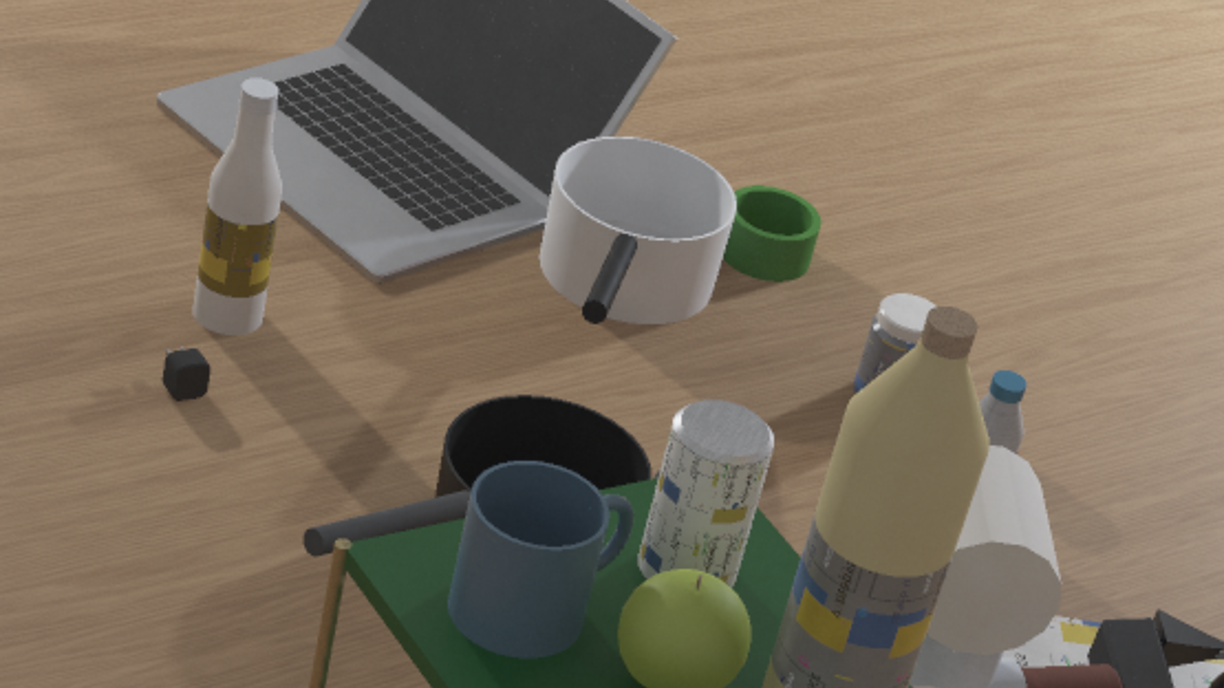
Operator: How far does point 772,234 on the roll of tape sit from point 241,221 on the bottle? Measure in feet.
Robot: 1.8 feet
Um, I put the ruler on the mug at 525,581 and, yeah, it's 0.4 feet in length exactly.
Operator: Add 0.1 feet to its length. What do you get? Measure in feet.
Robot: 0.5 feet
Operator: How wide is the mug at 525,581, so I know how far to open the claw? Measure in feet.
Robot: 0.3 feet
